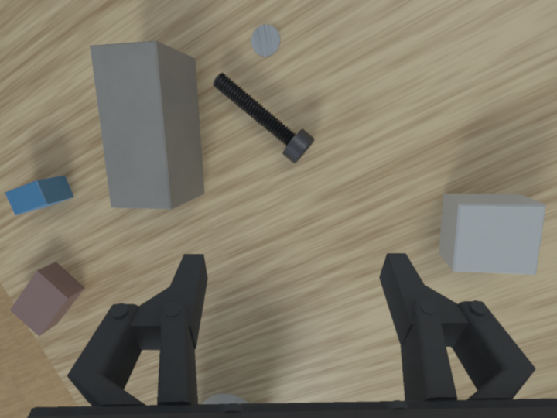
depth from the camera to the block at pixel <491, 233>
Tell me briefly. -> Maybe 213 mm.
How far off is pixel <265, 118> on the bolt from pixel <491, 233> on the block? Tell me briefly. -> 162 mm
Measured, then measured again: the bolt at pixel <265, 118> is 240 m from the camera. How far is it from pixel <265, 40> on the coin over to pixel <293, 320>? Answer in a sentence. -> The distance is about 217 mm.
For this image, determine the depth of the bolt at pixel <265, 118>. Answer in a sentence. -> 240 m can't be right. It looks like about 243 mm.
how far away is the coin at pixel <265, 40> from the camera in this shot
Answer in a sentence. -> Its depth is about 245 mm.
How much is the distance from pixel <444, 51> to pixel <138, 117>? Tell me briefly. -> About 200 mm apart.
